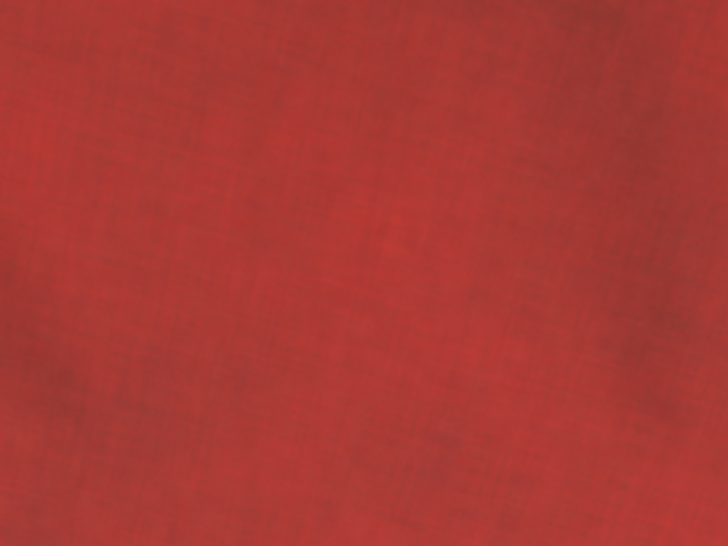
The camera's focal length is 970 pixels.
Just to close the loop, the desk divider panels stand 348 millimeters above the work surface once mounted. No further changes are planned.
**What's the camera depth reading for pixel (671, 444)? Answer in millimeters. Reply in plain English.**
Estimated at 177 millimetres.

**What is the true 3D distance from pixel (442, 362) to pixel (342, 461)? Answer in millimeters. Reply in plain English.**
~27 millimetres

